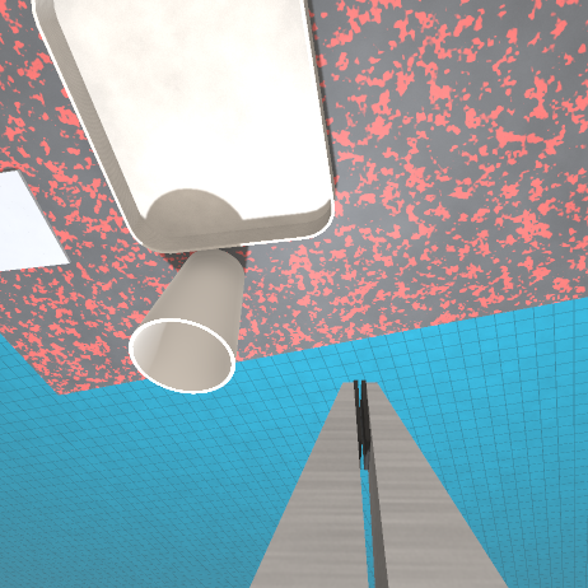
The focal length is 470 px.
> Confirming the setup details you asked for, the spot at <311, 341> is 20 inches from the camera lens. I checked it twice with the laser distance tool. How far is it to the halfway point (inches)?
10
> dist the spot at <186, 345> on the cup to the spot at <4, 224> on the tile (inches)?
8
